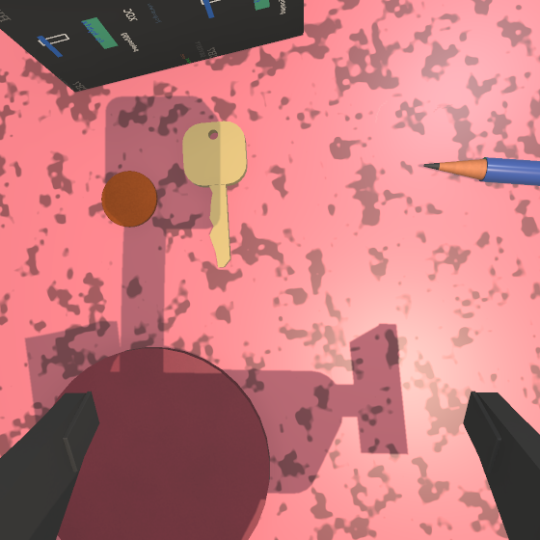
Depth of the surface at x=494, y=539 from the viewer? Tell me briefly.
Depth: 170 millimeters.

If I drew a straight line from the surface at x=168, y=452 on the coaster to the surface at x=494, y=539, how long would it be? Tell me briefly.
It's about 129 millimeters.

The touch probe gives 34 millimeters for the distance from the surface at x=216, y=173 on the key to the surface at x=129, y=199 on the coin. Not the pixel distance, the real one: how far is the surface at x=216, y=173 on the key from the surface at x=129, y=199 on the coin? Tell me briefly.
34 millimeters

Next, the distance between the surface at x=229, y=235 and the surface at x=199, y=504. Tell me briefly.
I get 97 millimeters.

